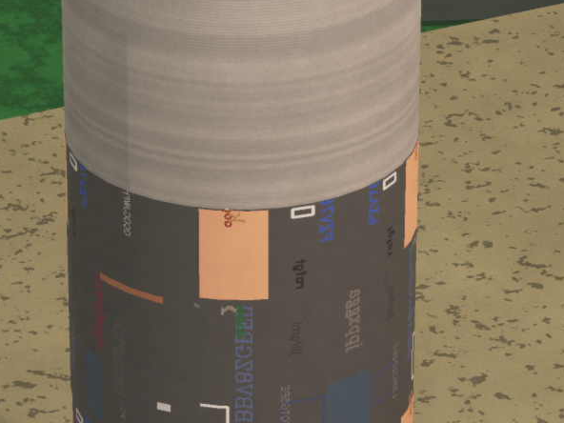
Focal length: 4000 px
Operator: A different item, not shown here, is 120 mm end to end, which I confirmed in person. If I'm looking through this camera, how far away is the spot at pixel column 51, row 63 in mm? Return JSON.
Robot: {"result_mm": 3161}
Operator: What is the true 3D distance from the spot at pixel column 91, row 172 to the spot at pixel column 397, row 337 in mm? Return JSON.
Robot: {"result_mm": 77}
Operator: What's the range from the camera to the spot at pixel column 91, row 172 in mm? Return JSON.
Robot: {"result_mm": 841}
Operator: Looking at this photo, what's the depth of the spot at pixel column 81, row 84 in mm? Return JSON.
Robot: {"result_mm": 835}
